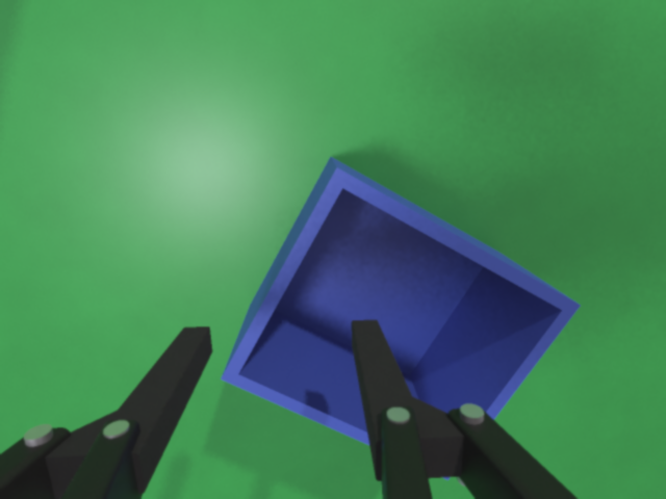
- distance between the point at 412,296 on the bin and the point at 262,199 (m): 0.103
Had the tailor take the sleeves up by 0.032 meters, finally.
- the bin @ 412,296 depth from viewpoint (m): 0.243
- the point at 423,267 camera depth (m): 0.238
